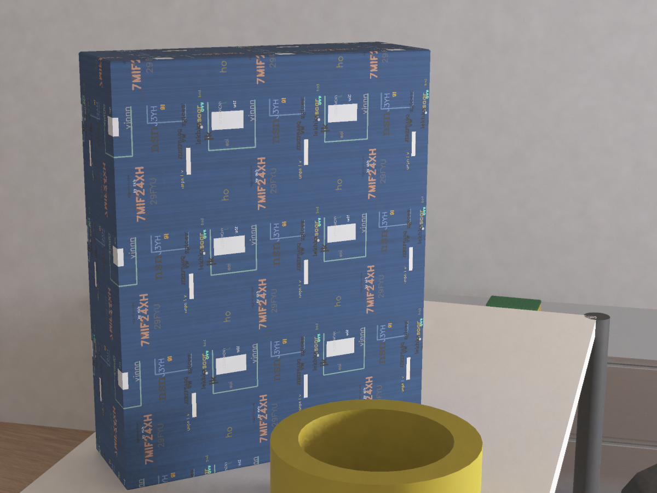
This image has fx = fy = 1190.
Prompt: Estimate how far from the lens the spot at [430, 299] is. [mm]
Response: The depth is 2426 mm.

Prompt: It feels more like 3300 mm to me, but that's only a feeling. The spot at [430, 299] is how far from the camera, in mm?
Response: Maybe 2426 mm.

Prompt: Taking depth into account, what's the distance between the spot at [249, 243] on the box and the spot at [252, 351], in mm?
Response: Around 61 mm, point to point.

